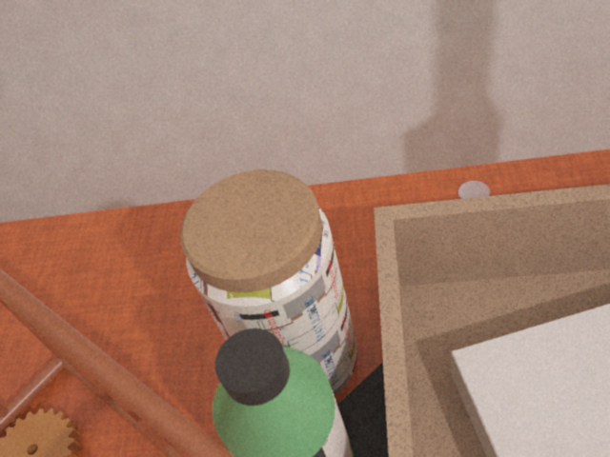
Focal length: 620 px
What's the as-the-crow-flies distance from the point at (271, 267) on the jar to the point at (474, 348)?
5.8in.

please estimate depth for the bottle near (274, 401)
10.4in.

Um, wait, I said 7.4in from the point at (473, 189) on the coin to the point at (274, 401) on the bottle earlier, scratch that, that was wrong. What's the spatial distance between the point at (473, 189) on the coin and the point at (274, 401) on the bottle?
10.7in.

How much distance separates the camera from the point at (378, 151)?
32.6in.

